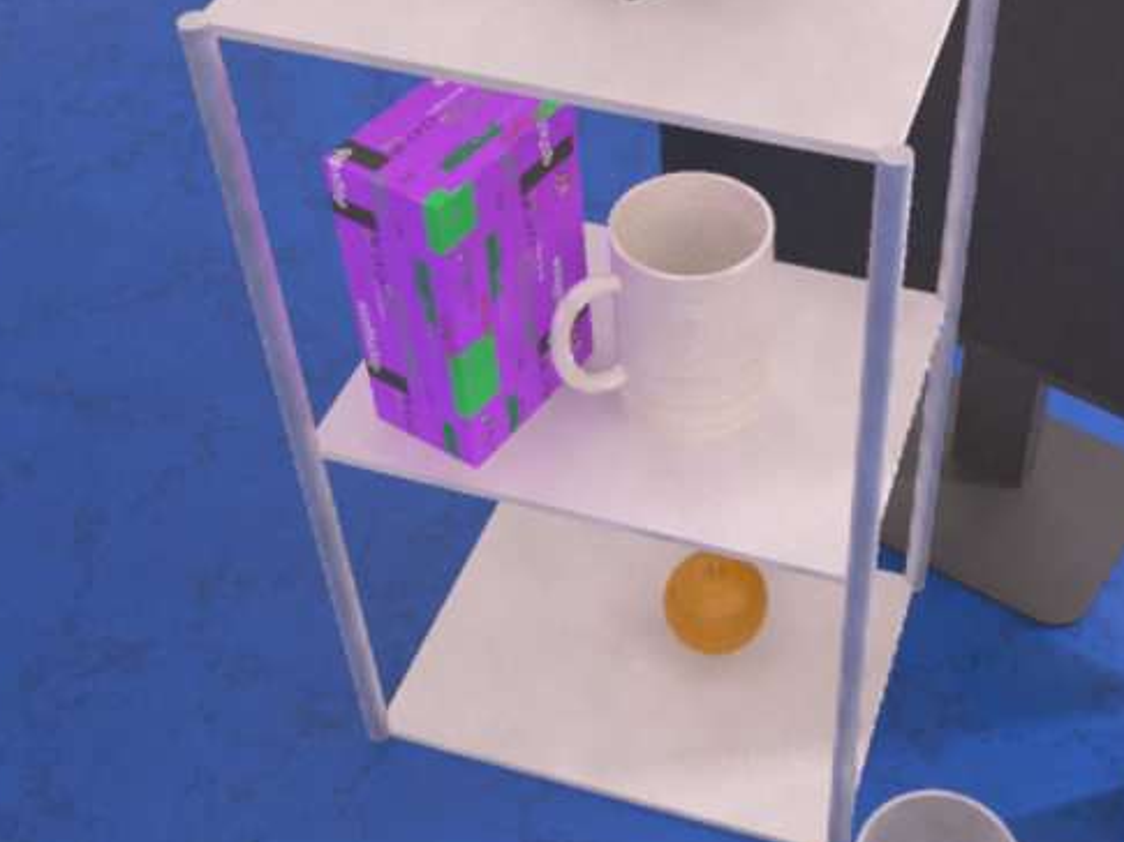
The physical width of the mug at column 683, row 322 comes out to 10.3 cm.
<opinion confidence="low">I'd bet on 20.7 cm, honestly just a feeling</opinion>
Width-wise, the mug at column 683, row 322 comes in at 10.3 cm.
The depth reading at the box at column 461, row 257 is 74.9 cm.
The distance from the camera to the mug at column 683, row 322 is 79.3 cm.
